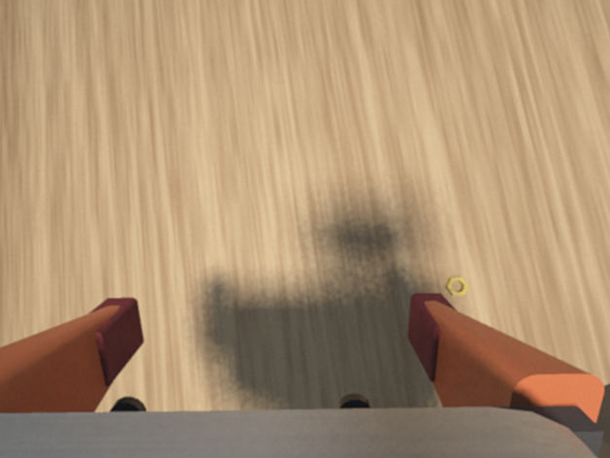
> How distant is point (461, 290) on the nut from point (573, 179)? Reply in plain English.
Just about 8.8cm.
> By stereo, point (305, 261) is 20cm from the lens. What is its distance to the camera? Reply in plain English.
That's given as 20cm.
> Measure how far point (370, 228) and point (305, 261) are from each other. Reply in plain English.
Straight line: 4.4cm.
